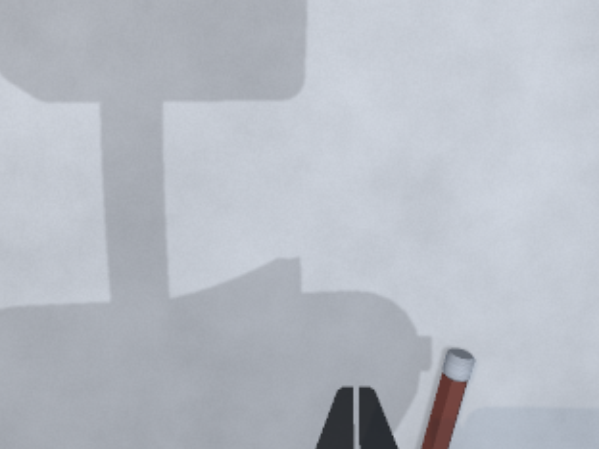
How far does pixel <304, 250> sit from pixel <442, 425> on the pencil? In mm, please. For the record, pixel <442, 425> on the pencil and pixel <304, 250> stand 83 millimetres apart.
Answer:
Using the given value, 83 millimetres.
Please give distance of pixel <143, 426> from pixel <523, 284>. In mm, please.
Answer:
148 millimetres
